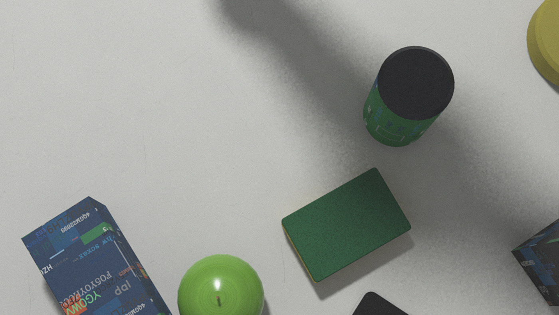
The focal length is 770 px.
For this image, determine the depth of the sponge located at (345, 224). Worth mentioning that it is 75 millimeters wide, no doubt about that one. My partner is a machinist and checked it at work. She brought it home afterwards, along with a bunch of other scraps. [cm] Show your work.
True size ≈ 7.5 cm (as stated)
Edges: (327, 193), (363, 256)
Size in the image = sqrt((363 - 327)^2 + (256 - 193)^2) = 73 px
Distance = focal length * true size / size in the image = 770 * 7.5 / 73 = 79.1 cm
